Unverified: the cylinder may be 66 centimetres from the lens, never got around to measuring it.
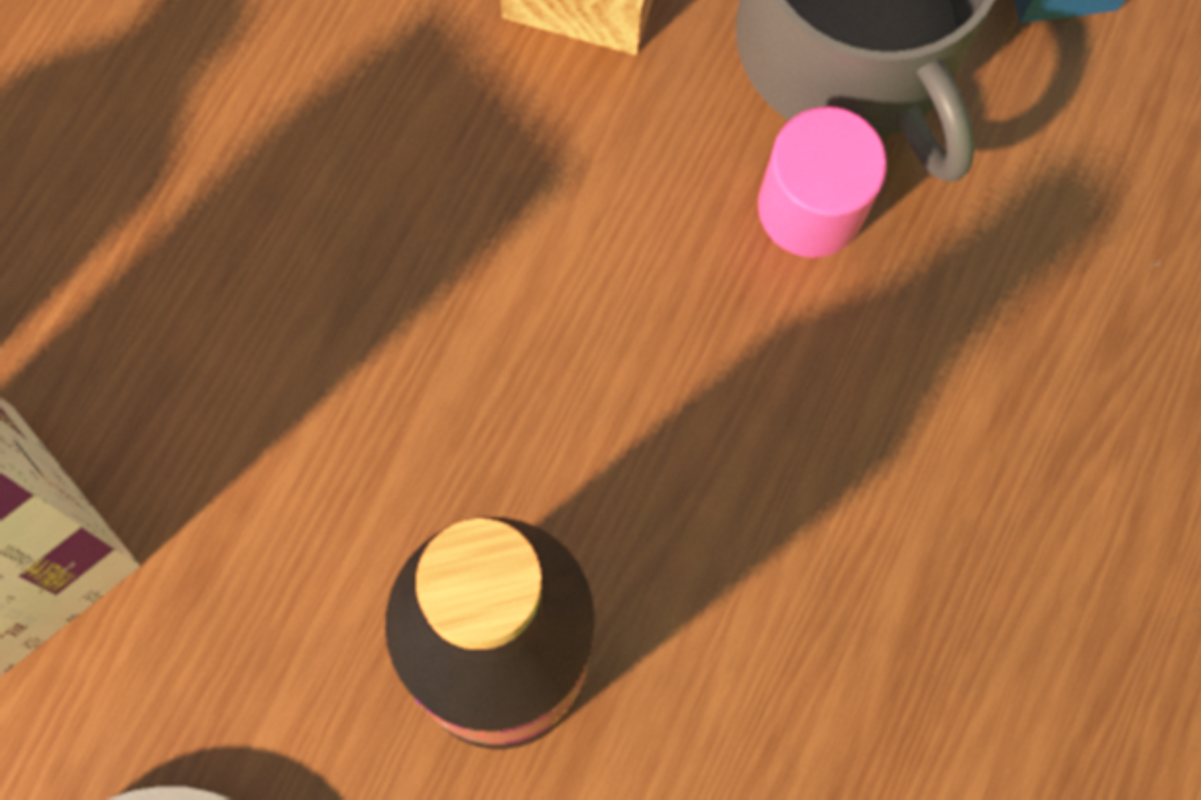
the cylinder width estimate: 3.9 centimetres
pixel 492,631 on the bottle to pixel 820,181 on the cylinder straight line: 26.9 centimetres
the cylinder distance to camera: 72.2 centimetres
